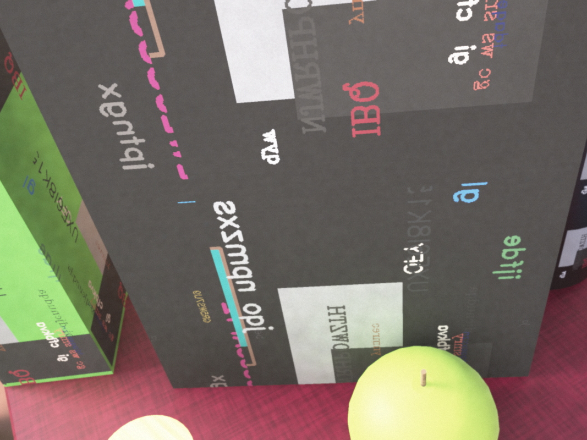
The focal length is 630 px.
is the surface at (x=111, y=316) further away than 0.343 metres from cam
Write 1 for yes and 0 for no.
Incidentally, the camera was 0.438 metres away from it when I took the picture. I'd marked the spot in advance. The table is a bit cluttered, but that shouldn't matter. 1
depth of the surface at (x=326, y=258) about 0.32 metres
